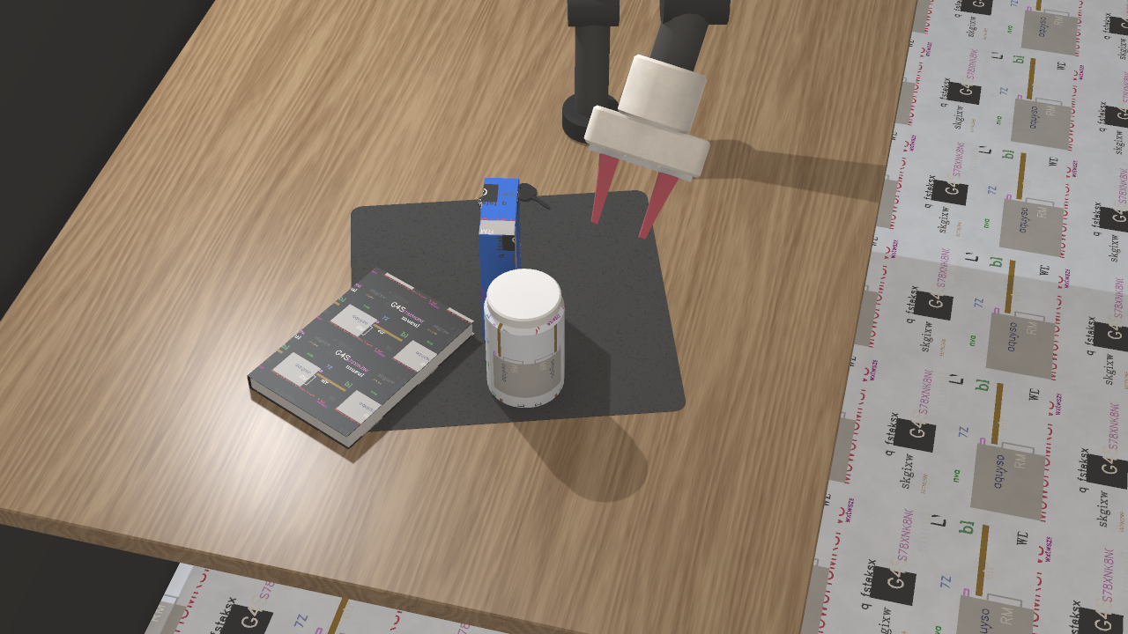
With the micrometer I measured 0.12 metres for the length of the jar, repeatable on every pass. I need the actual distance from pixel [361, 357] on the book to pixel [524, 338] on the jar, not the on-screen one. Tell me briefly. I get 0.17 metres.
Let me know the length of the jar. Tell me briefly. The answer is 0.12 metres.
